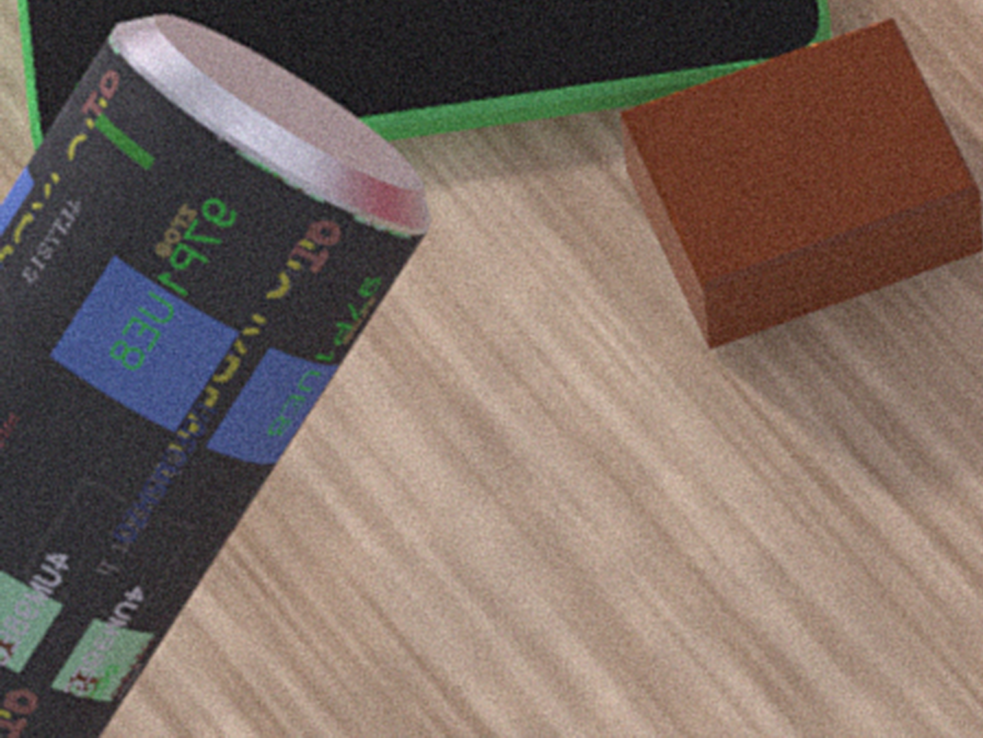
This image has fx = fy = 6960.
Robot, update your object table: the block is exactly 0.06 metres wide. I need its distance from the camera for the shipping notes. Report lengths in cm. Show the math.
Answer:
True size = 6.0 cm (from the question)
Opposite edges: (658, 233), (949, 128)
Apparent size = √((949 − 658)² + (233 − 128)²) = 309 px
Distance = focal length × true size / apparent size = 6960 × 6.0 / 309 = 135.1 cm
